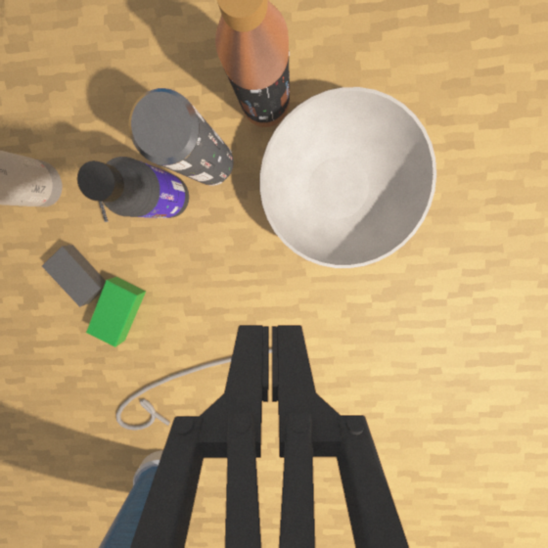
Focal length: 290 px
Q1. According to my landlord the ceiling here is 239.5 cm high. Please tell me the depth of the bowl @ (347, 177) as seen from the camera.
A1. 33.1 cm

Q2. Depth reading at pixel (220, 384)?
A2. 39.2 cm

